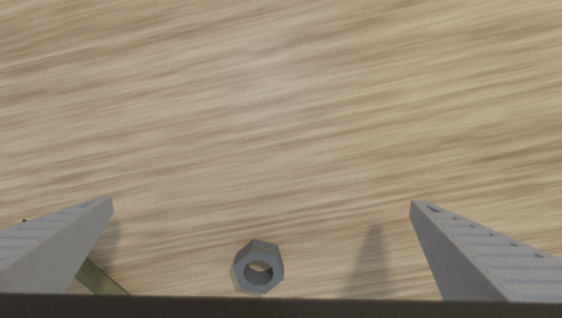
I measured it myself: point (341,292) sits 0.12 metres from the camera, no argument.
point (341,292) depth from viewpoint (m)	0.12
